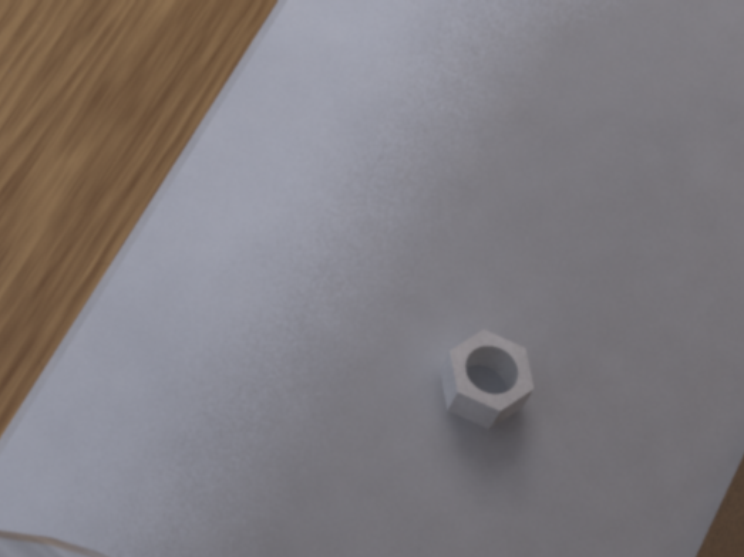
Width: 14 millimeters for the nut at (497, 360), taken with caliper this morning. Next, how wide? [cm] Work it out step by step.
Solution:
Real size ≈ 1.4 cm, as given
No estimate is needed, so the answer is 1.4 cm.
